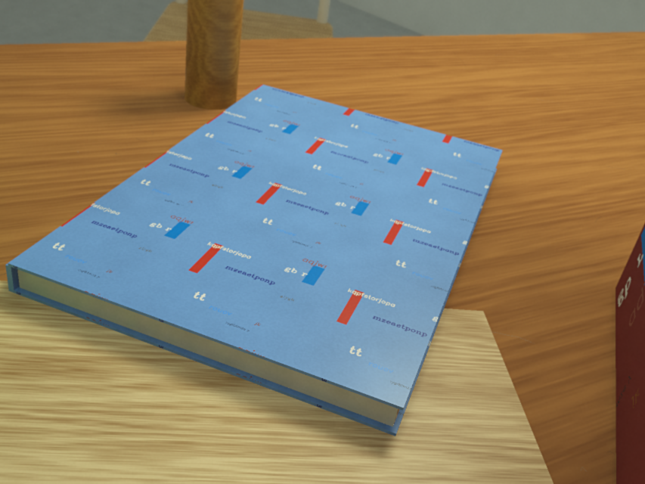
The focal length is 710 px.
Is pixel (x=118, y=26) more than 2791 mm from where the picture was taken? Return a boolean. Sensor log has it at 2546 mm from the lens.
False
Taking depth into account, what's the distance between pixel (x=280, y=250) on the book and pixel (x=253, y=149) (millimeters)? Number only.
63
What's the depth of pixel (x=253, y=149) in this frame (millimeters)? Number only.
251
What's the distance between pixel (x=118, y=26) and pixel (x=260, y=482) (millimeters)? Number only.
2636
